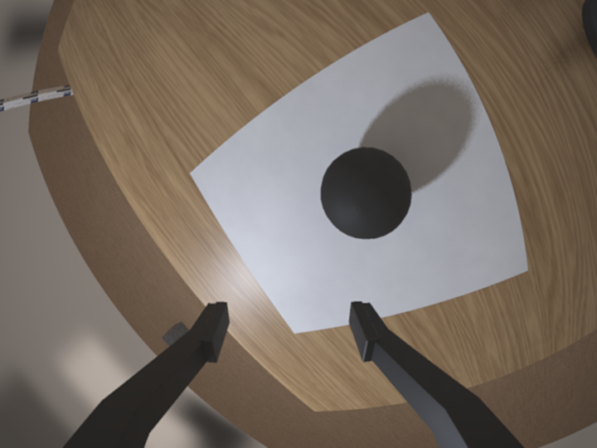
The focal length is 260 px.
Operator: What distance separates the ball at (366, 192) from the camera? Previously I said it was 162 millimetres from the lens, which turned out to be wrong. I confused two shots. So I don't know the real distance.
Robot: 164 millimetres.
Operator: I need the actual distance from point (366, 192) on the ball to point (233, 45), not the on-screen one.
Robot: 208 millimetres.
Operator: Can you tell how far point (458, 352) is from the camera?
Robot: 266 millimetres.
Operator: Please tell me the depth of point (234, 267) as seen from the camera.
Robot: 347 millimetres.
